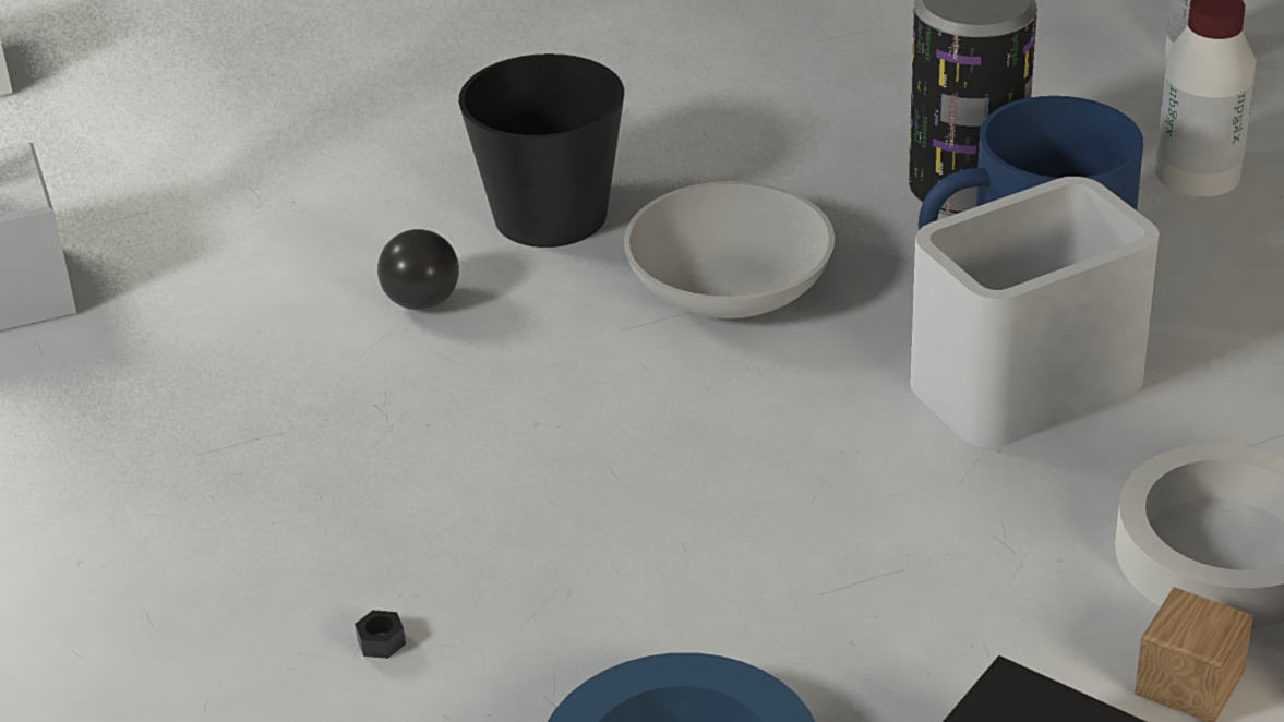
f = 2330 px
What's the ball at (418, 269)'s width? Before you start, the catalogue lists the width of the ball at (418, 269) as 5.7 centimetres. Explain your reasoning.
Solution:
Physical size ≈ 5.7 cm (as stated)
So the width is 5.7 cm.
